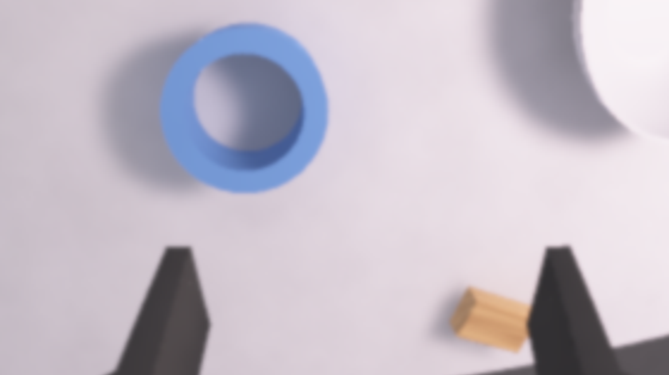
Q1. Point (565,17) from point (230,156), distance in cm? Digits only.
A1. 26.2

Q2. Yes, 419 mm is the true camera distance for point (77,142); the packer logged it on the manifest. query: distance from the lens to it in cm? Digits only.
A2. 41.9

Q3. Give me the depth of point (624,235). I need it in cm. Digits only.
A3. 47.9

